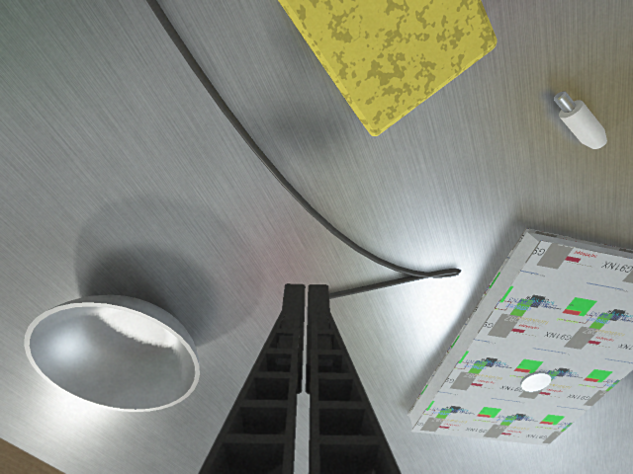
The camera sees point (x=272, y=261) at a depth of 8.4 inches.
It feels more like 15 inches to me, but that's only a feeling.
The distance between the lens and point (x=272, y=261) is 8.4 inches.
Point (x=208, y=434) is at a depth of 12.5 inches.
